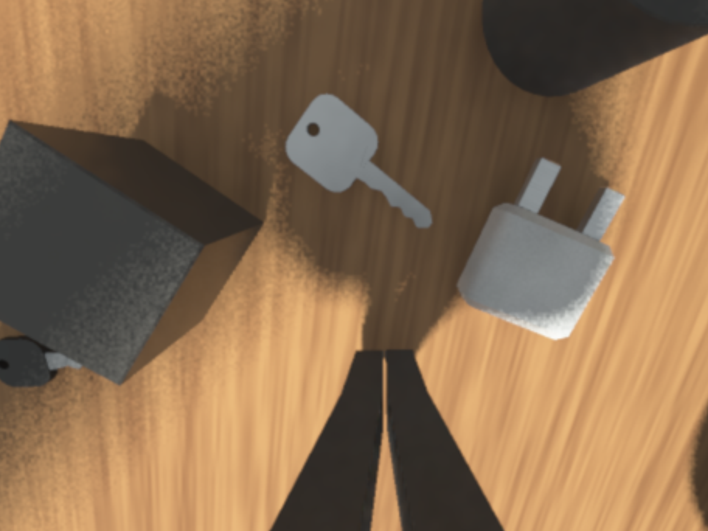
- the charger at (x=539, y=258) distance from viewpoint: 10 cm.
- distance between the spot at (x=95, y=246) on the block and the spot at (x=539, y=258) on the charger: 10.9 cm.
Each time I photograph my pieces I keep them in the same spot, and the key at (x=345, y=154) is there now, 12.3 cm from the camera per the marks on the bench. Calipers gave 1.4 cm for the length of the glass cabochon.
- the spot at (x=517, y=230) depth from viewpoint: 10.8 cm.
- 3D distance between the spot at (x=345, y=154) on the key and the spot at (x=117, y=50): 7.7 cm.
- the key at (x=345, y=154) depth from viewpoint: 12.3 cm.
